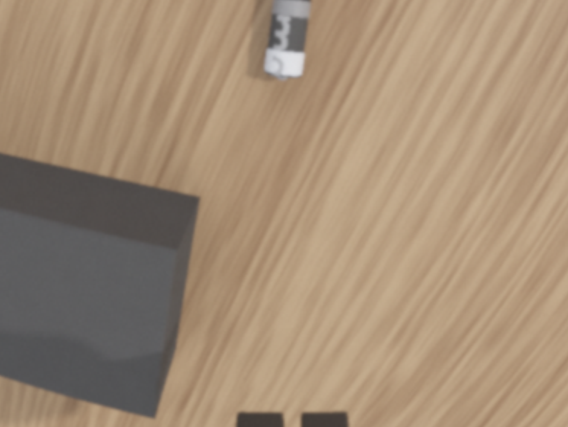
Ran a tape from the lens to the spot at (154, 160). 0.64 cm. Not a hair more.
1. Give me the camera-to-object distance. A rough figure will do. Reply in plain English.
It looks closer to 17 cm, so I'd double-check that 0.64 cm.
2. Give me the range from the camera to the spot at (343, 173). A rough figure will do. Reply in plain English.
Estimated at 17 cm.
